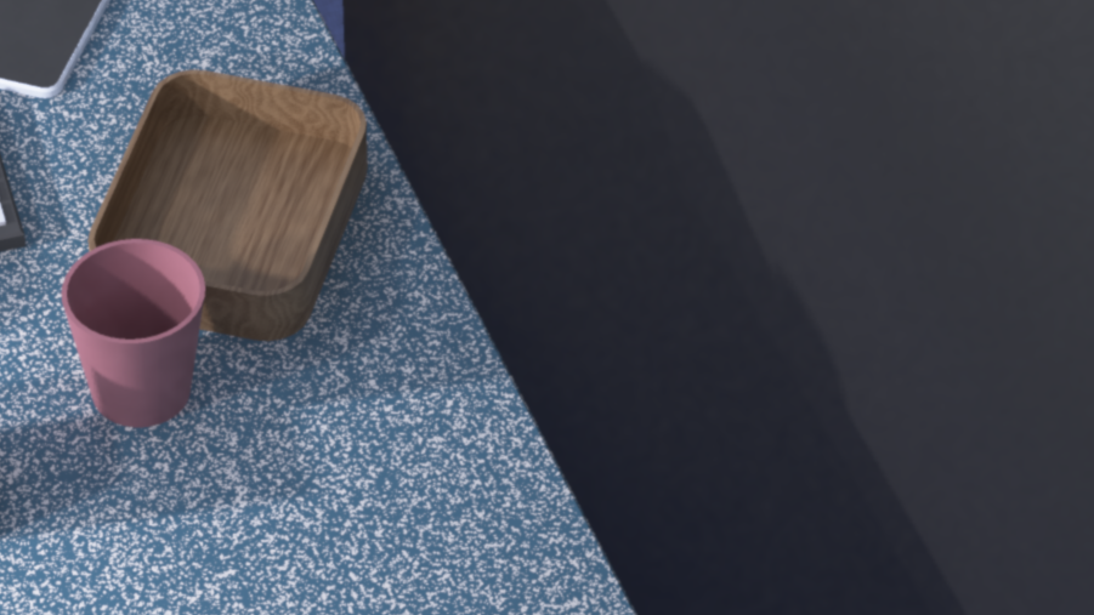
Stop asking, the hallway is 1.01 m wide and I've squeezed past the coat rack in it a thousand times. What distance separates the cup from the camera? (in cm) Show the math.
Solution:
Actual size: about 7.1 cm
Edge pixels: (72, 332), (198, 332)
Size in the image = 198 - 72 = 126 px
Focal length: about 4990 px
Depth = focal length * actual size / size in the image = 4990 * 7.1 / 126 = 281.2 cm
